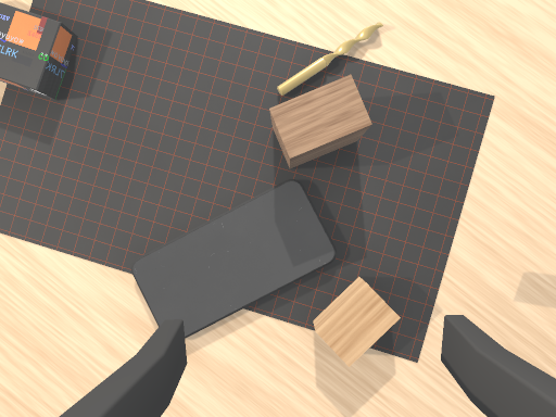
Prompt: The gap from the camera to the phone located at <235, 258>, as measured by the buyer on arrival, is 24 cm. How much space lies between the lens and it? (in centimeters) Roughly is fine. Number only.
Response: 24

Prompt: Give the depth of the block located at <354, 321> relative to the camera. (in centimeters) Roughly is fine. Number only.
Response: 22

